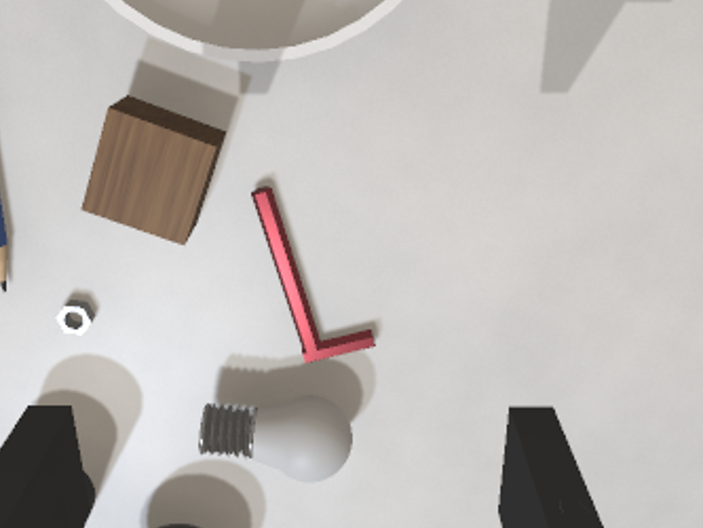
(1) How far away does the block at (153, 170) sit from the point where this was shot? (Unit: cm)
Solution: about 20.9 cm
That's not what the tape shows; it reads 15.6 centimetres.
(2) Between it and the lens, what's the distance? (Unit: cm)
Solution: 15.6 cm
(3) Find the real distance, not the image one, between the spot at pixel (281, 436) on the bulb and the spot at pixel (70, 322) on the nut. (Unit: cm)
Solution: about 5.8 cm
